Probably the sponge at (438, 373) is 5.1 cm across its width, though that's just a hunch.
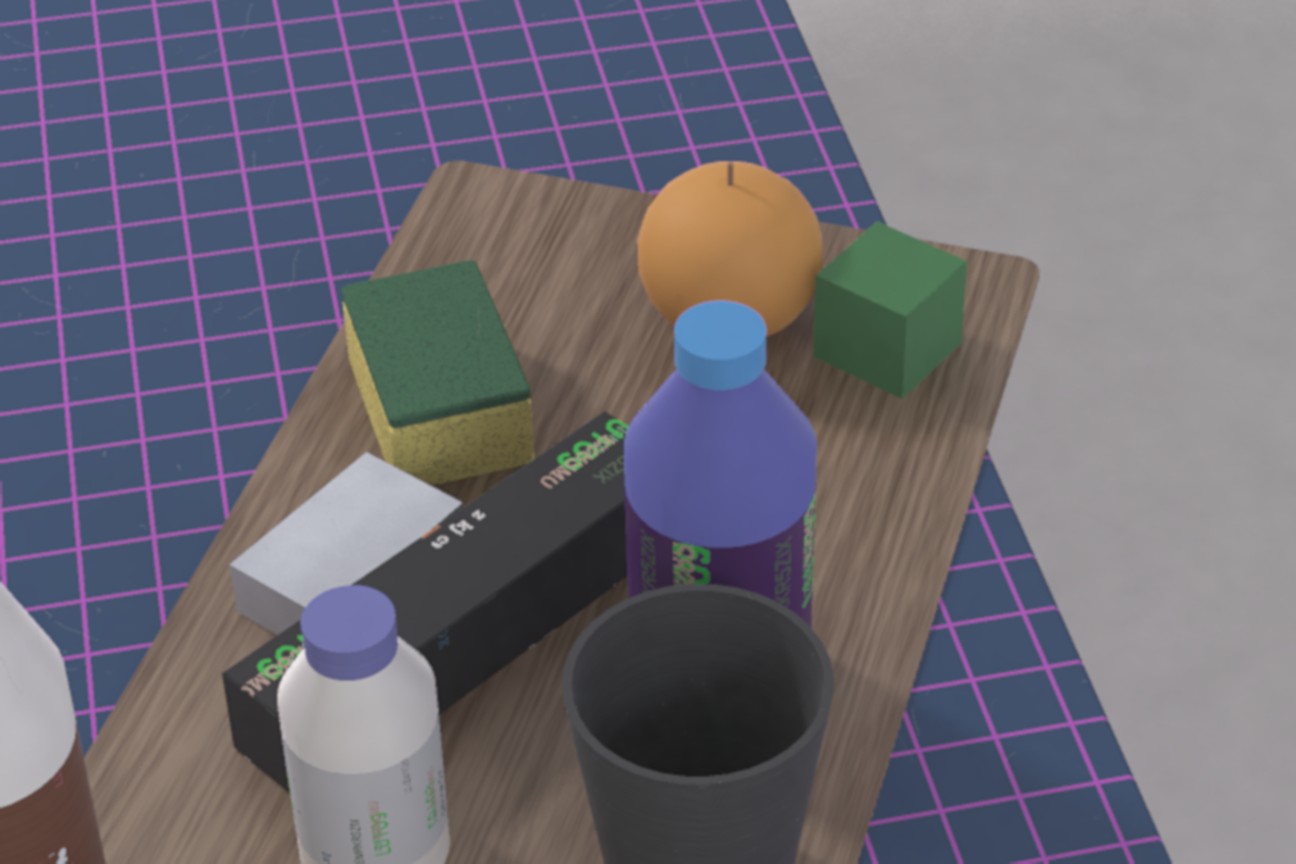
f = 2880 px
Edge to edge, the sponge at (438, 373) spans 6.5 cm.
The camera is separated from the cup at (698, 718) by 97.6 cm.
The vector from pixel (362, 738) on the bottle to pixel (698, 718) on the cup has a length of 11.9 cm.
